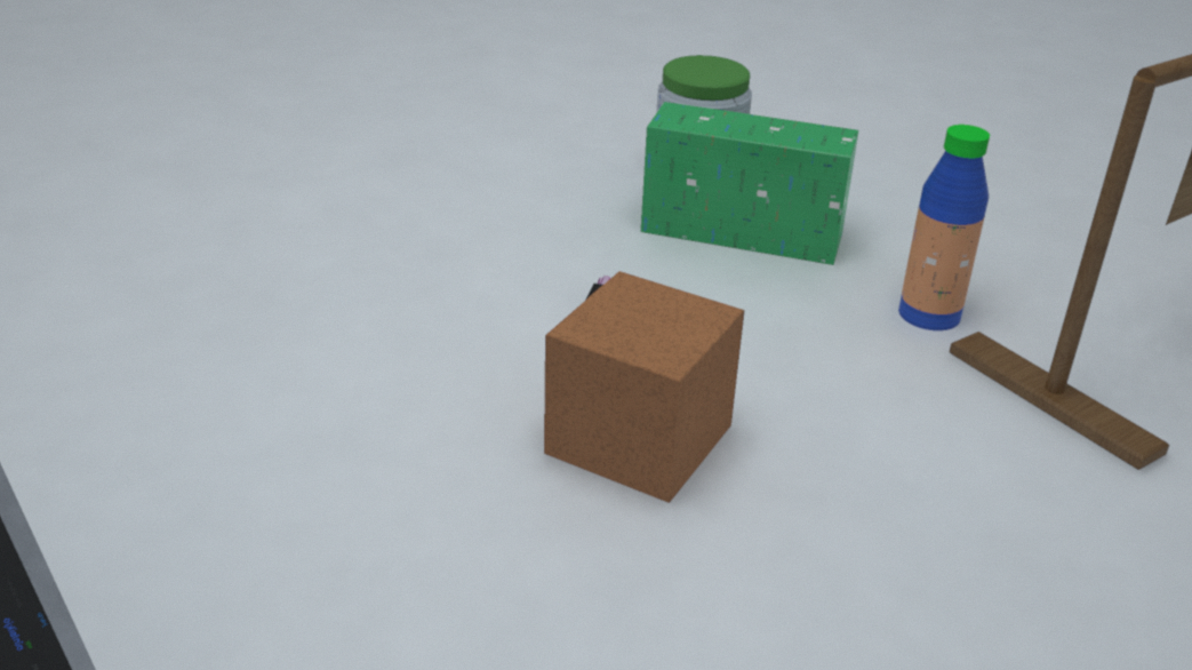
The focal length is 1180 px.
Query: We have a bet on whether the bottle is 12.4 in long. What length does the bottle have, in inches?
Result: 6.2 in
